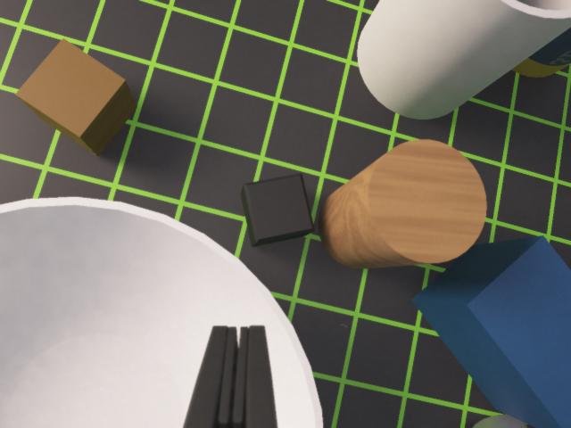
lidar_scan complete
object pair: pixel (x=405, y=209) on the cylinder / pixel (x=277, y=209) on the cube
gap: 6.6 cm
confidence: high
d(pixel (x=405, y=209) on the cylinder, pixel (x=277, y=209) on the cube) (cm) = 6.6
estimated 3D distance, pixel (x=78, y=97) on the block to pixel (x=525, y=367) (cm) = 22.2
